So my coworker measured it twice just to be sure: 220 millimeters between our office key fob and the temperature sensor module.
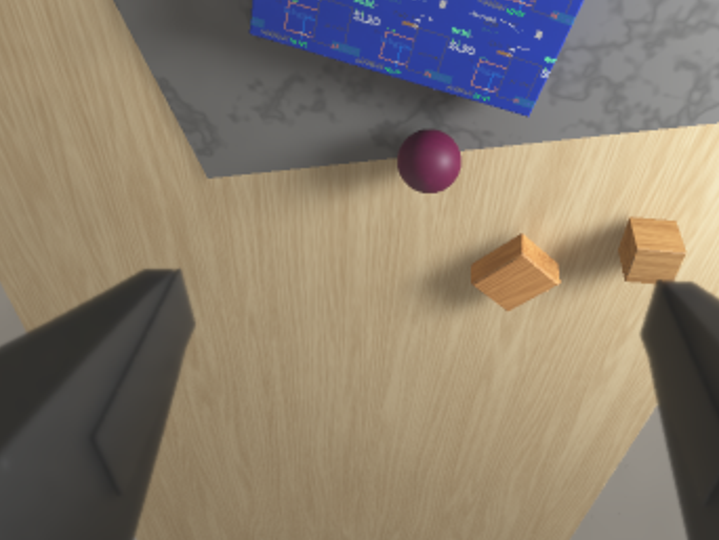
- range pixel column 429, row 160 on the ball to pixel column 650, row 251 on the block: 159 millimeters
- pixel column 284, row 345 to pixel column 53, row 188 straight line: 225 millimeters
